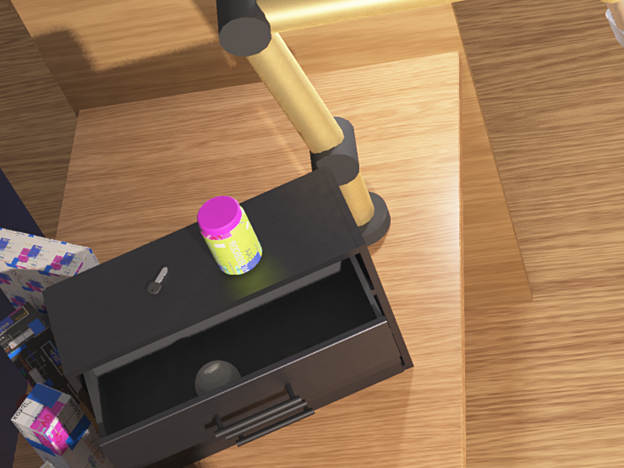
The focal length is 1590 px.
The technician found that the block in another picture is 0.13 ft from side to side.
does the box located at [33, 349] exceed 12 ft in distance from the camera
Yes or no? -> No.
